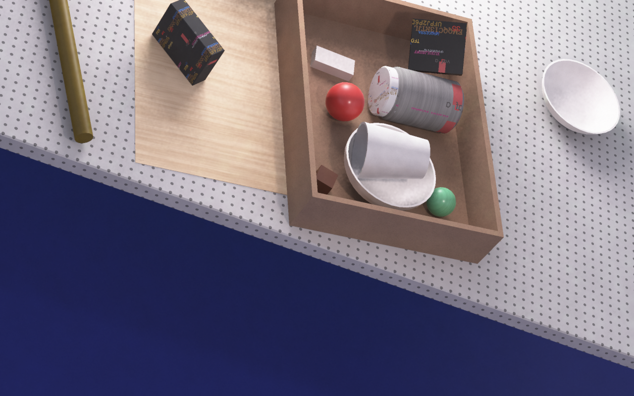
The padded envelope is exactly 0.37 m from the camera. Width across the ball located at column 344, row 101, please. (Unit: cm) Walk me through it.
Depth ≈ 260.7 cm
Edge pixels: (325, 101), (364, 101)
Size in pixels = 364 - 325 = 39 px
Focal length ≈ 1810 px
Actual size = depth × size in pixels / focal length = 260.7 × 39 / 1810 = 5.6 cm
